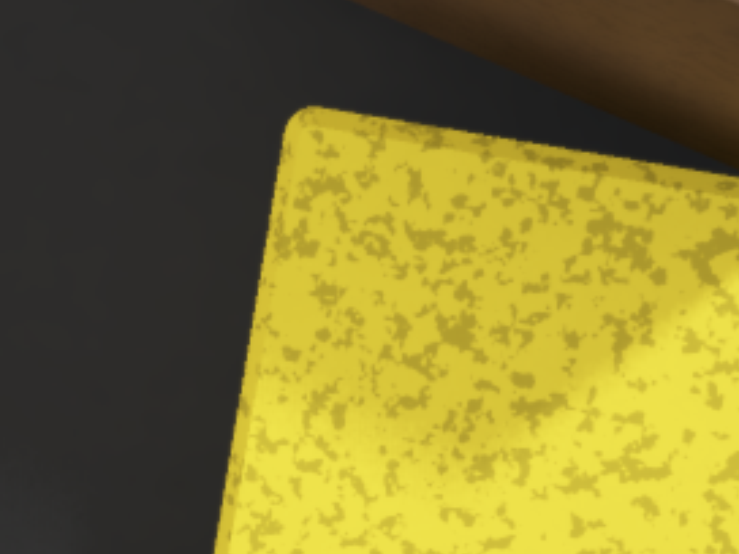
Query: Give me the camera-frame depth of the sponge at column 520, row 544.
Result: 9.8 cm
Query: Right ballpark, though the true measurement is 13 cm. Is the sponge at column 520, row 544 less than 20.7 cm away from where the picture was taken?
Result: yes
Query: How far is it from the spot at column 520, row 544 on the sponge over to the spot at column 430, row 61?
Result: 8.8 cm
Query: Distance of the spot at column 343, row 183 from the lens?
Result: 12.9 cm
